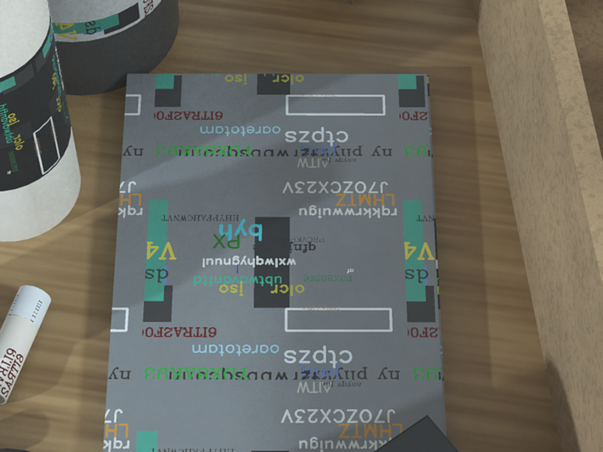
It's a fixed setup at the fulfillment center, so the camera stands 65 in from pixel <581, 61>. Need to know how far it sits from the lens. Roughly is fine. It's 65 in away.
